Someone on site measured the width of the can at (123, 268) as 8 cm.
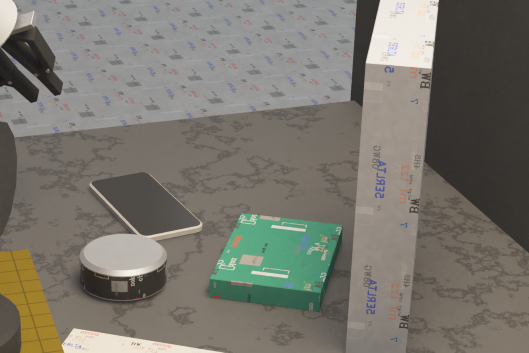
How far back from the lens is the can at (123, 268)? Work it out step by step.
Real span ≈ 8.0 cm (your figure)
Endpoints: (79, 268), (166, 268)
Span in the image = 166 - 79 = 87 px
Focal length ≈ 1440 px
Distance = focal length × real span / span in the image = 1440 × 8.0 / 87 = 132.4 cm
